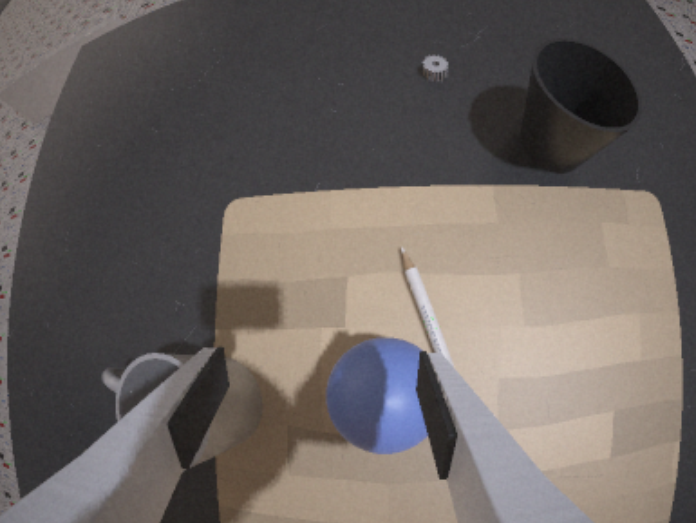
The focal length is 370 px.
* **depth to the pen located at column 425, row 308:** 230 millimeters
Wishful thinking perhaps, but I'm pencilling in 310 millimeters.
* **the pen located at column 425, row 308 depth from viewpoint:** 230 millimeters
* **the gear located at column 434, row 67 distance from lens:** 274 millimeters
